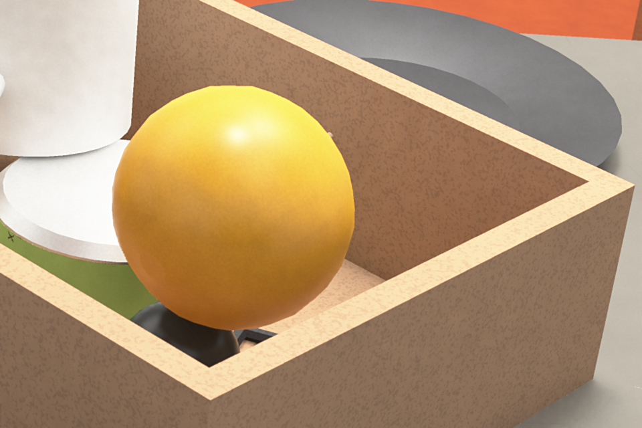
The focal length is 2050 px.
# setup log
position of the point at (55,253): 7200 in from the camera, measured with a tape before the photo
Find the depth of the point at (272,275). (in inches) 23.1 in.
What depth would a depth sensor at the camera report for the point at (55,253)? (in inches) I think there's been a mix-up: it looks like 26.2 in, not 7200 in.
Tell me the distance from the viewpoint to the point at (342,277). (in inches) About 29 in.
